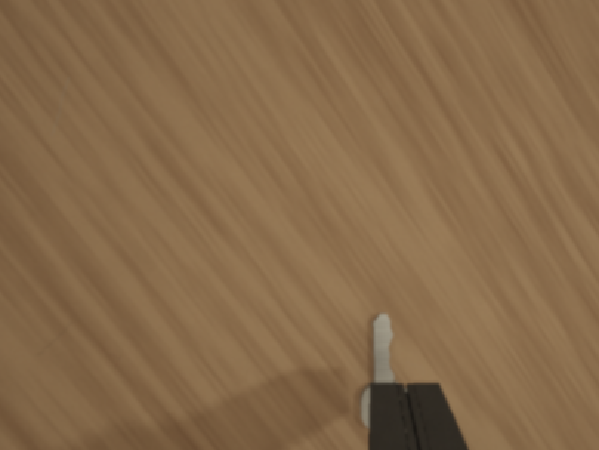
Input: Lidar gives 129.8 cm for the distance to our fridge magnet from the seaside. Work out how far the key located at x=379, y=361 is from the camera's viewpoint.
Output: 15 cm.
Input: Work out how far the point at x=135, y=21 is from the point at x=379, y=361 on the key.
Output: 15.4 cm.
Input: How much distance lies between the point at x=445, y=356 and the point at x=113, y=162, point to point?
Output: 14.7 cm.
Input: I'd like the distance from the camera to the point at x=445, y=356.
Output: 15.5 cm.
